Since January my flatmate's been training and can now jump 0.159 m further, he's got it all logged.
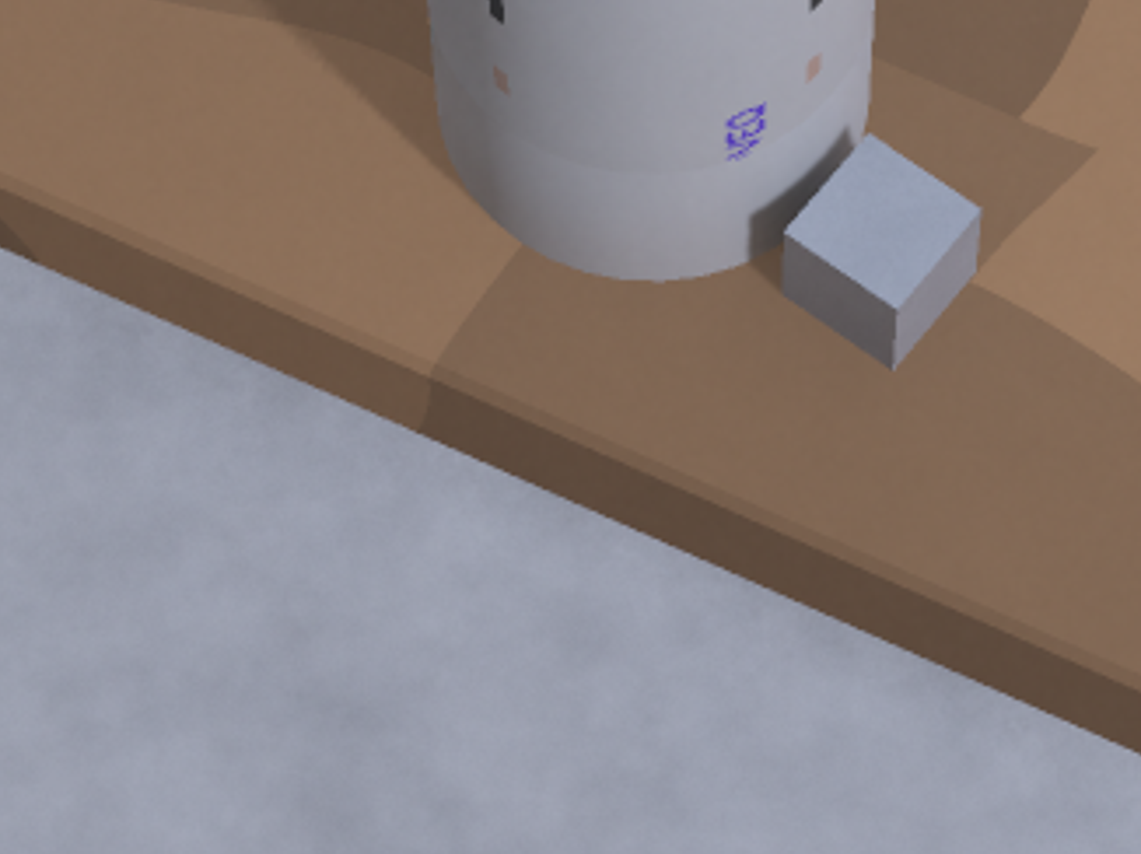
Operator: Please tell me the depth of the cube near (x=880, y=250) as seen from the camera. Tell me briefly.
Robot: Close to 0.921 m.
